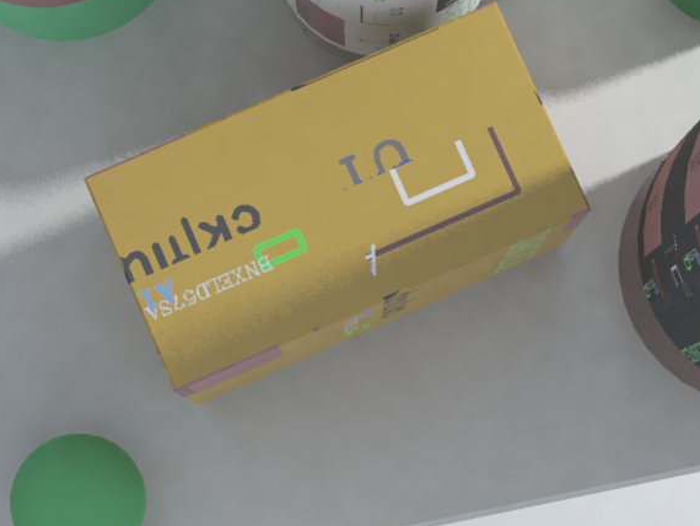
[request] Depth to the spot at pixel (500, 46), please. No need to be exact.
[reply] about 49 centimeters
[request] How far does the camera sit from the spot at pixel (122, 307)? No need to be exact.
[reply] about 56 centimeters
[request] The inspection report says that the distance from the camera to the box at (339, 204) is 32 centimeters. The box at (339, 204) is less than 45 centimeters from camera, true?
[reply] yes
